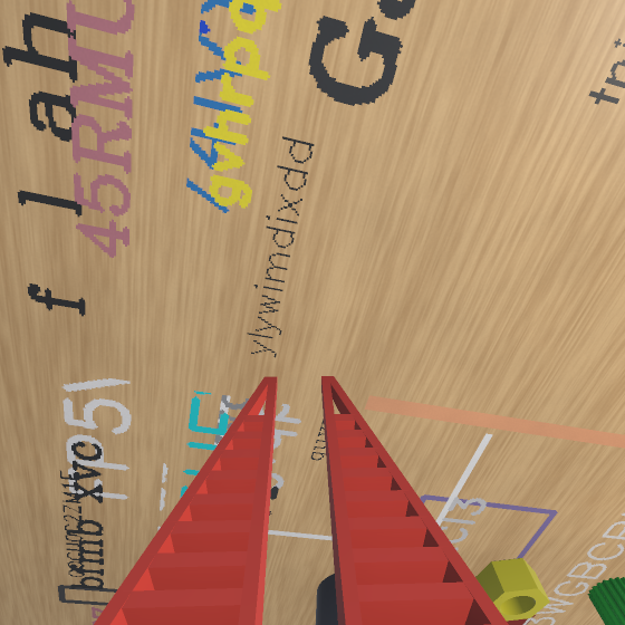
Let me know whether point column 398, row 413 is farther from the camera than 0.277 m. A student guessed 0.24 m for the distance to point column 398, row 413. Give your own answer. nope
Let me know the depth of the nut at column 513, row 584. The camera is 0.227 m from the nut at column 513, row 584.
